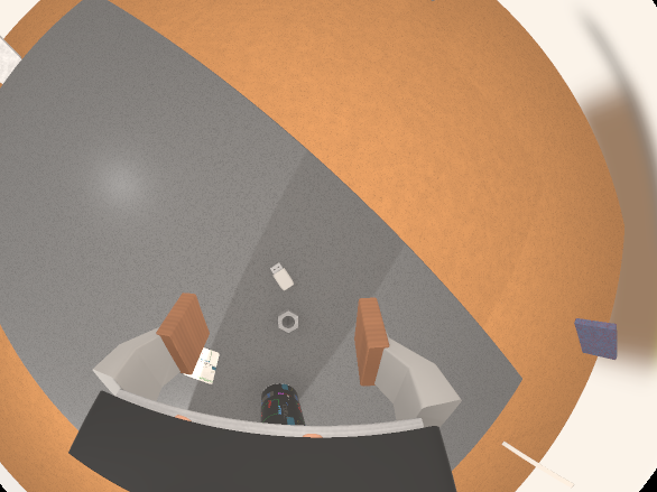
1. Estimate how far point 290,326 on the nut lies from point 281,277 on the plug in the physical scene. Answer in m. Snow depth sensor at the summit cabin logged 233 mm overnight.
Somewhere around 0.066 m.
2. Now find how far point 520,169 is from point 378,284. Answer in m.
~1.834 m
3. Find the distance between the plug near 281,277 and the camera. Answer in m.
It's about 0.313 m away.
